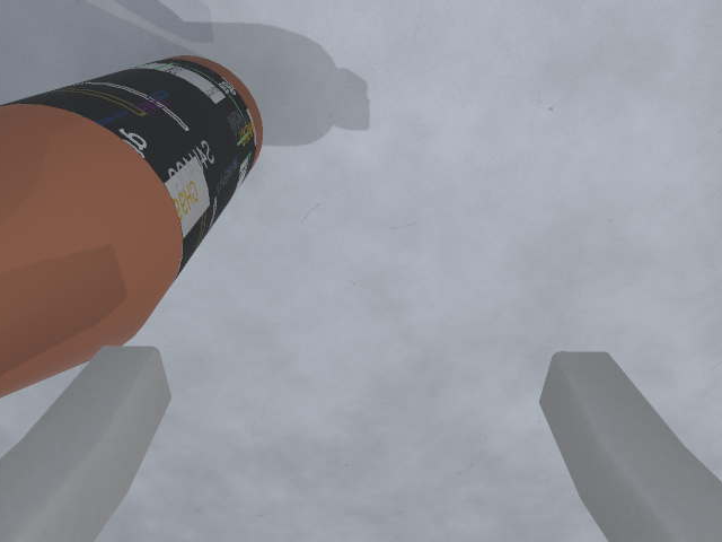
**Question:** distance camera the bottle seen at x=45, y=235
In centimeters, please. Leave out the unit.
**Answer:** 8.4

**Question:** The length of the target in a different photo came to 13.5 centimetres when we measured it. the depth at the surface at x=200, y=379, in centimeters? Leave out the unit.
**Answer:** 28.5

